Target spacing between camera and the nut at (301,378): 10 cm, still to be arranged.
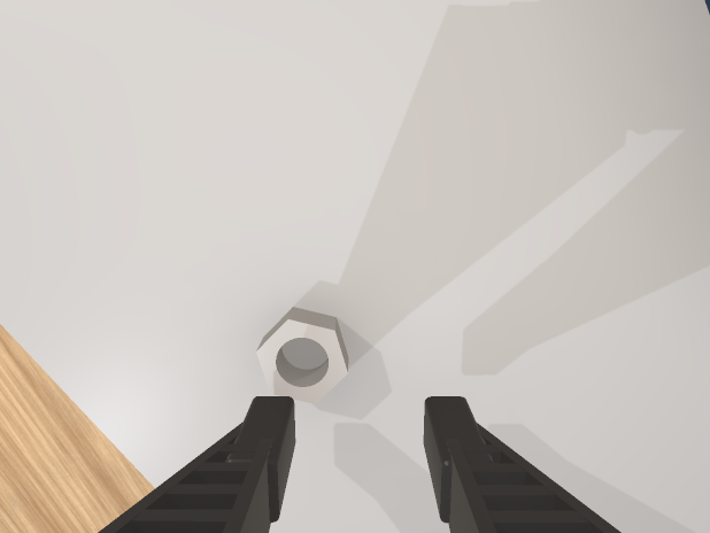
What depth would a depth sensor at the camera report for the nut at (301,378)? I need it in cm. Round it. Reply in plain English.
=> About 12 cm from the camera.
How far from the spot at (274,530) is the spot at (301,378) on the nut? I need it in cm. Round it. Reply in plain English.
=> I get 5 cm.
